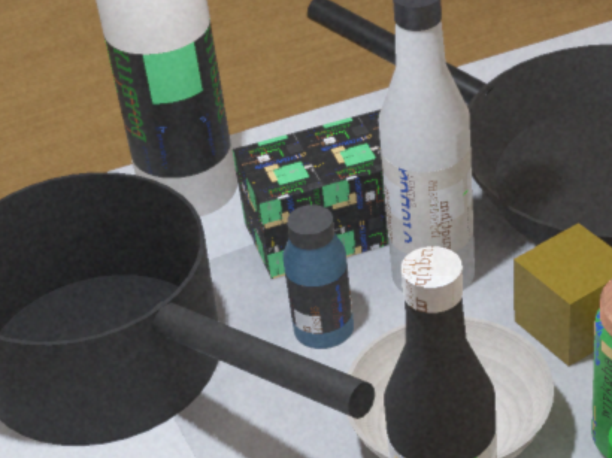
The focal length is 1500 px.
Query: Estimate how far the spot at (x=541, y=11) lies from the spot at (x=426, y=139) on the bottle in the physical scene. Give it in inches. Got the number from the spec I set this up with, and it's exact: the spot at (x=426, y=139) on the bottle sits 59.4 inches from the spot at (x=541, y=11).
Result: 59.4 inches.
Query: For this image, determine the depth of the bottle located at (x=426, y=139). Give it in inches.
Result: 27.8 inches.
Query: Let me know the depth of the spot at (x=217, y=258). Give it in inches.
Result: 32.1 inches.
